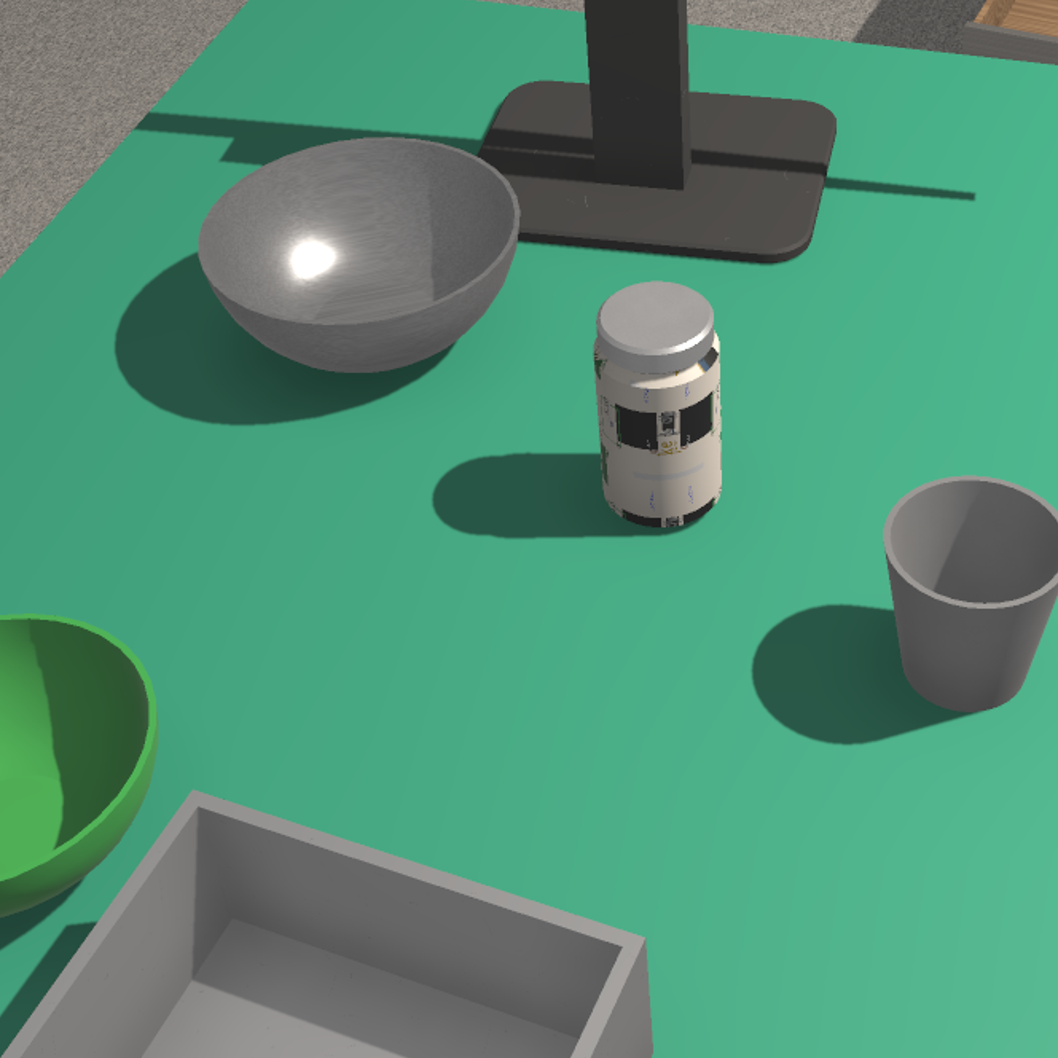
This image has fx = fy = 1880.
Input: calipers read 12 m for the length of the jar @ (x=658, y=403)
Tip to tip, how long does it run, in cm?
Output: 12 m can't be right. It looks like about 12.2 cm.
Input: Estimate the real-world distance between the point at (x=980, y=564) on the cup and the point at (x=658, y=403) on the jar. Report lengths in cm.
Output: ~16.6 cm
